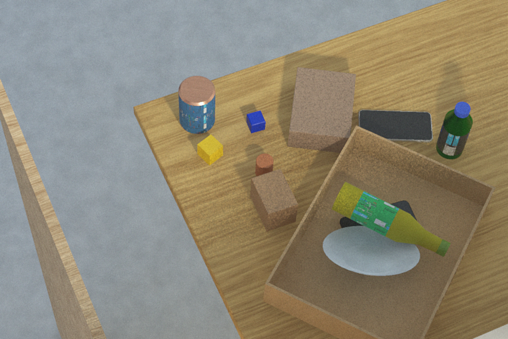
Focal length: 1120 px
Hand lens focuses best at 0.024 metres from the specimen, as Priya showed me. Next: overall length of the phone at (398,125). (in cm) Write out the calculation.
Distance ≈ 233.7 cm
Edges: (359, 125), (432, 127)
Apparent size = sqrt((432 - 359)^2 + (127 - 125)^2) = 73 px
True size = distance * apparent size / focal length = 233.7 * 73 / 1120 = 15.2 cm
